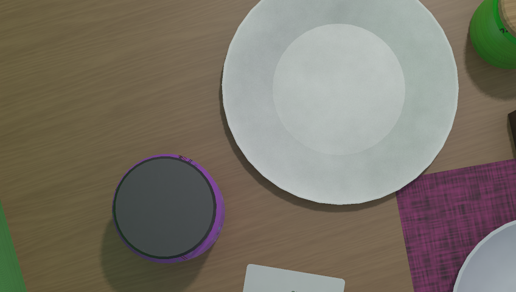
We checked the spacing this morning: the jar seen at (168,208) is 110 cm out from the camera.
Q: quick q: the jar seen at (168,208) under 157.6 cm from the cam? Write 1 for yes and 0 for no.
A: 1
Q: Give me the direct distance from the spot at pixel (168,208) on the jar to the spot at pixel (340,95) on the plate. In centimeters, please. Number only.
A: 27.9
